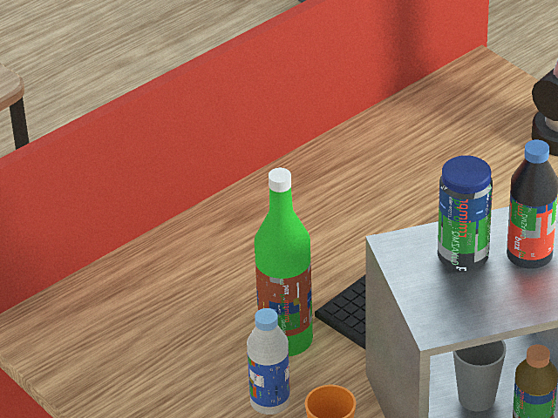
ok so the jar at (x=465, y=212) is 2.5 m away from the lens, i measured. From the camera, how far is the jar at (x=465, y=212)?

Depth: 2.5 m.

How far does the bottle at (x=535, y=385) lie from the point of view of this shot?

That's 2.6 m.

